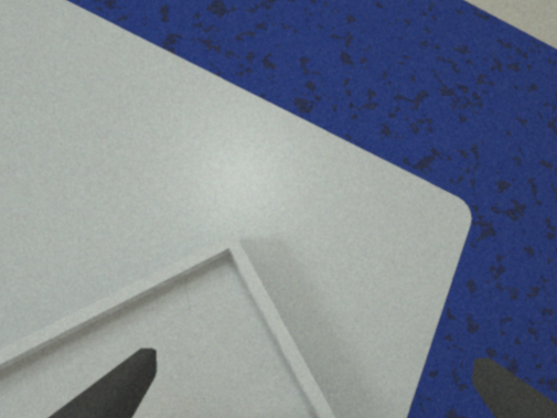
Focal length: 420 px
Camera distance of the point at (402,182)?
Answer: approximately 251 millimeters
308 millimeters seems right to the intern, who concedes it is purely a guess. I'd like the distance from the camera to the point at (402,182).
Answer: approximately 251 millimeters
